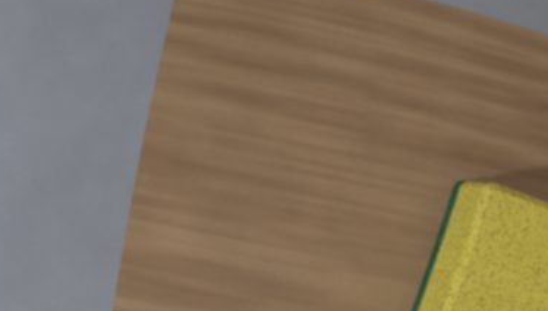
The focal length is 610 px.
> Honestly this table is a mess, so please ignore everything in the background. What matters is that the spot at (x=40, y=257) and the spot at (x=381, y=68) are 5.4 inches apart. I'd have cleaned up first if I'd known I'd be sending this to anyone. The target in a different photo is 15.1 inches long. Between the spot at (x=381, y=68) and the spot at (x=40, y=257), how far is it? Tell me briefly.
From what you told me, 5.4 inches.
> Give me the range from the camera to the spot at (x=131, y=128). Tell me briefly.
The camera is 8 inches from the spot at (x=131, y=128).
